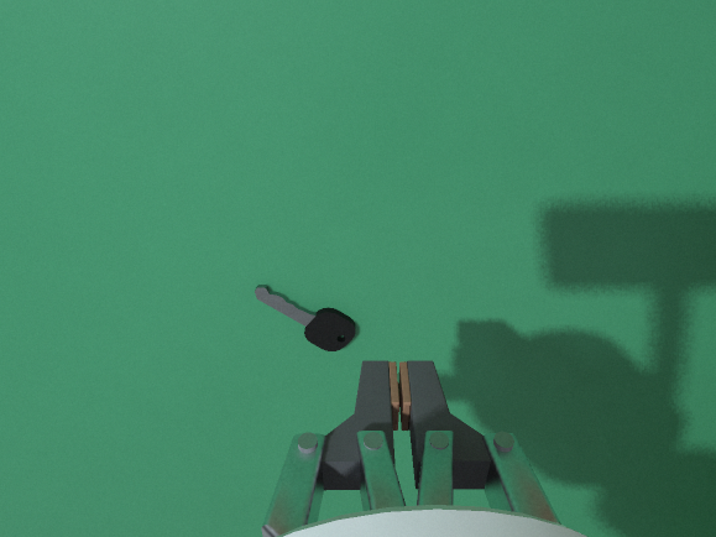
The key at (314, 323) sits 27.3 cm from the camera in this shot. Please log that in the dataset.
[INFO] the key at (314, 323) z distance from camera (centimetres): 27.3
